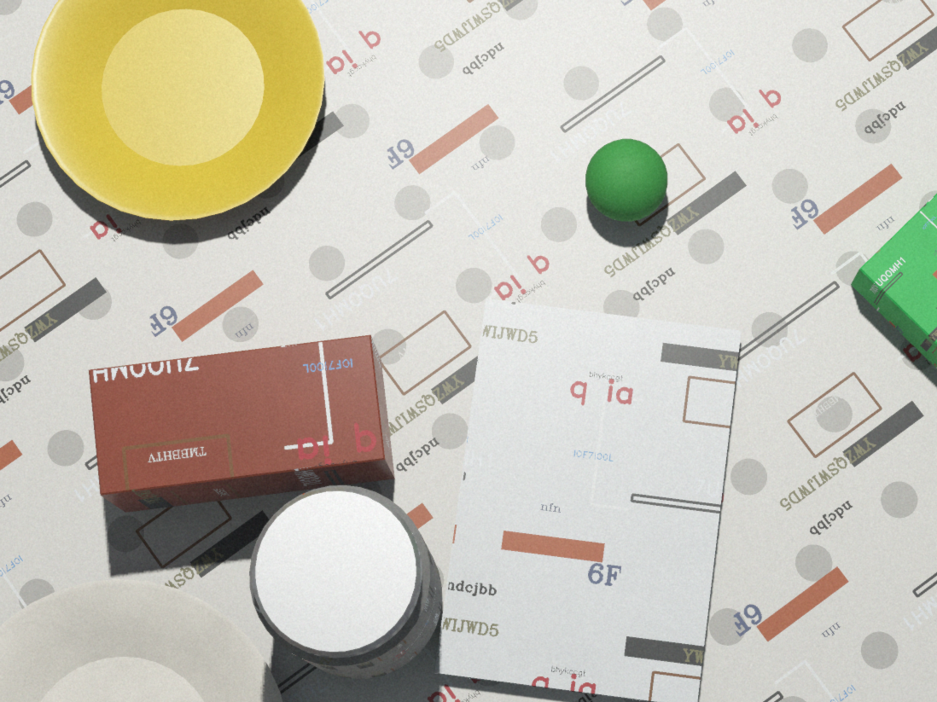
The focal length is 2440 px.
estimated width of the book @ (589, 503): 5.2 in
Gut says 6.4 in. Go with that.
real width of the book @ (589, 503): 5.2 in
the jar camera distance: 43.6 in
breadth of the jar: 3.3 in
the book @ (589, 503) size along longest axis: 7.6 in
